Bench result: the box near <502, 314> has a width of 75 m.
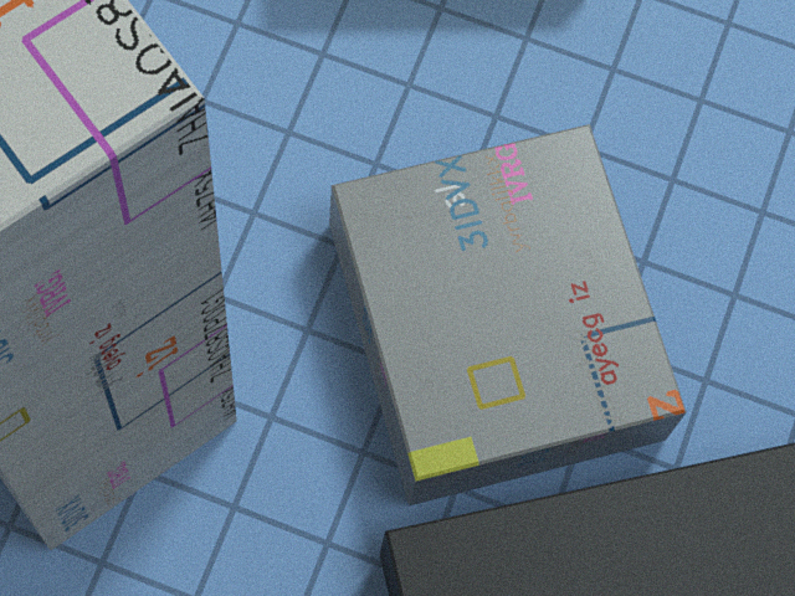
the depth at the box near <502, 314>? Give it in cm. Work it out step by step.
75 m can't be right, so I'll go by the picture.
Real span ≈ 7.5 cm
Edge pixels: (366, 350), (638, 273)
Span in pixels = √((638 - 366)² + (350 - 273)²) = 283 px
Focal length ≈ 1880 px
Distance from the camera = focal length × real span / span in pixels = 1880 × 7.5 / 283 = 49.8 cm
